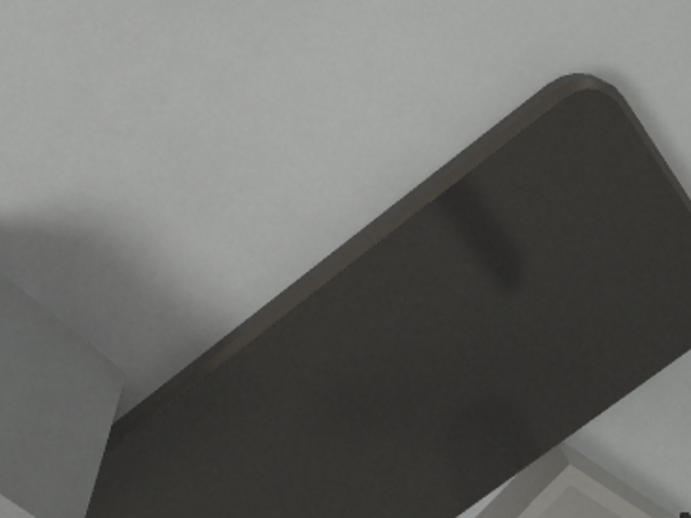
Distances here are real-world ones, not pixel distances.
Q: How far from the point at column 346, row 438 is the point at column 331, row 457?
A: about 0.6 cm
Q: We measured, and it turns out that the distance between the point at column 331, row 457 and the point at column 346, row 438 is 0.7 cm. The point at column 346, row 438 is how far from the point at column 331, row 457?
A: 0.7 cm
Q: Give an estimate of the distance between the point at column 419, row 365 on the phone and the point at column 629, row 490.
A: about 8.8 cm
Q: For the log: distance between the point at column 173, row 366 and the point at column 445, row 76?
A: about 10.2 cm
